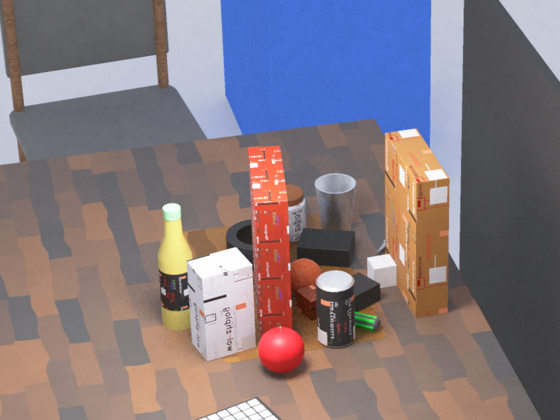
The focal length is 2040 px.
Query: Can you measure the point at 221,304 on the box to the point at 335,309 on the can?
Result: 0.2 m
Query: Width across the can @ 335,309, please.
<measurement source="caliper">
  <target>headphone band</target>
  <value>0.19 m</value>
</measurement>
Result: 0.06 m
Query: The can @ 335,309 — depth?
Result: 3.49 m
